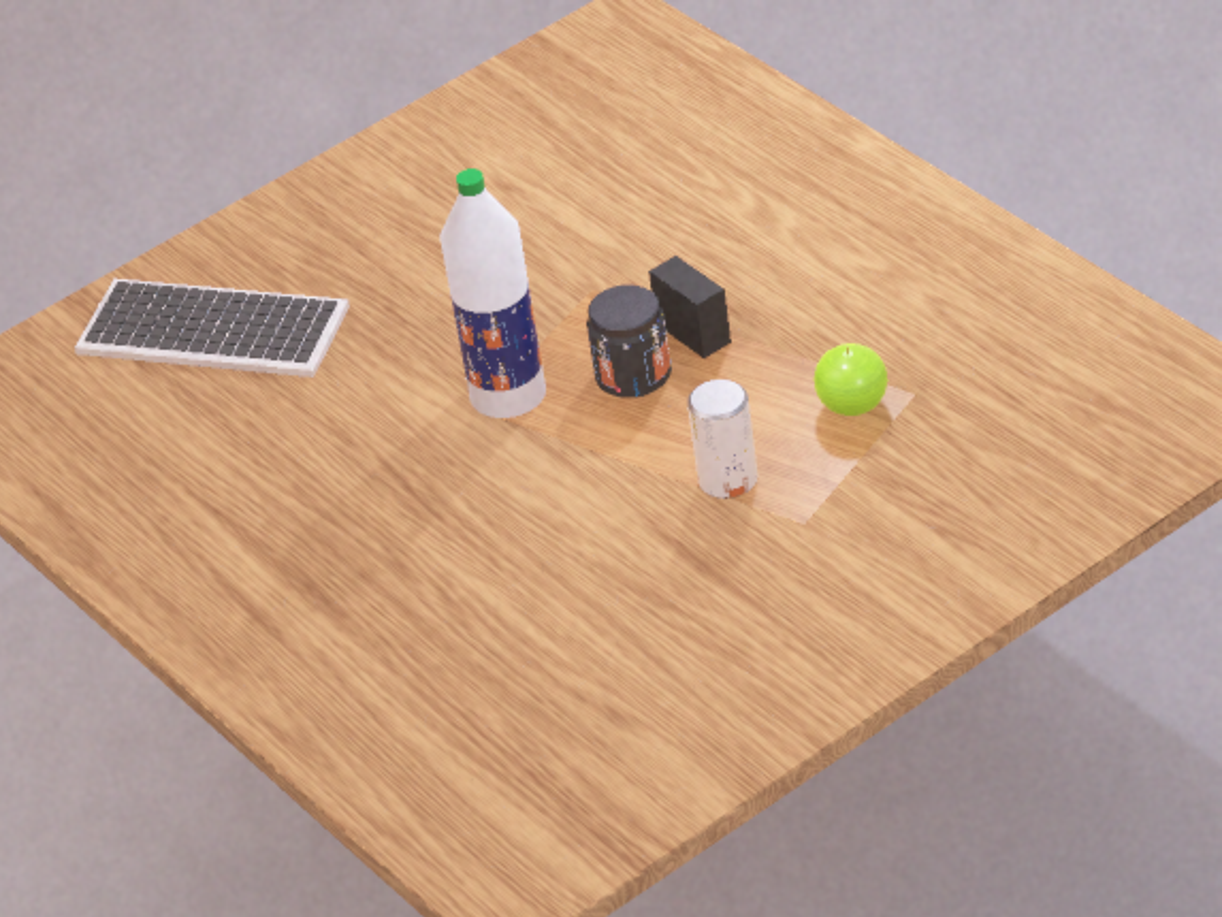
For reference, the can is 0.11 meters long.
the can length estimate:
0.11 meters
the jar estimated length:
0.1 meters
